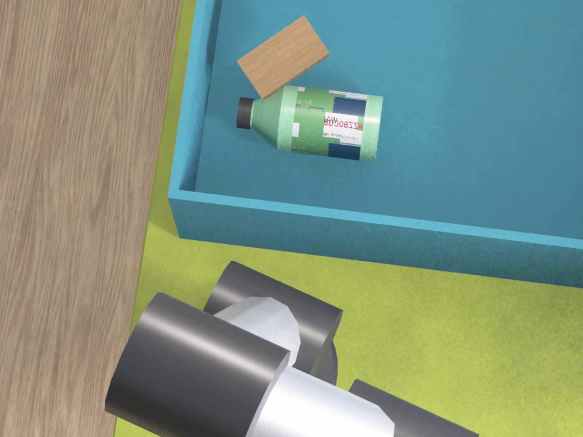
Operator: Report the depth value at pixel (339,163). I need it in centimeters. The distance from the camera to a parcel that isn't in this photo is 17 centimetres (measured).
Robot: 227
